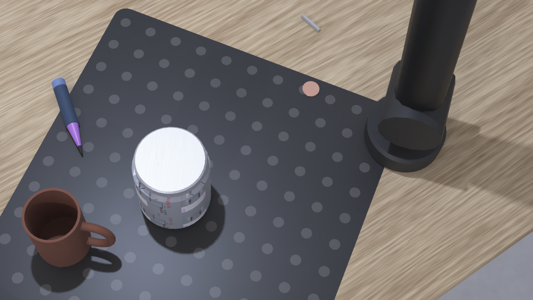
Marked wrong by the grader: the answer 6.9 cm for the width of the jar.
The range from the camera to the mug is 107.7 cm.
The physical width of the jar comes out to 8.7 cm.
